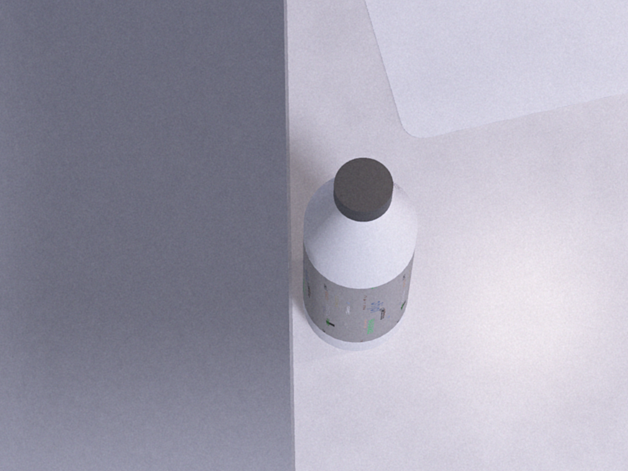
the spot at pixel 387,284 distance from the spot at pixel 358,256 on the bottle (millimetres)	37
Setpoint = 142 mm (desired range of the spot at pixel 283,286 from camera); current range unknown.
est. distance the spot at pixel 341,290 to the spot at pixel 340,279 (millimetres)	15
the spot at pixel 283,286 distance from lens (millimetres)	2045
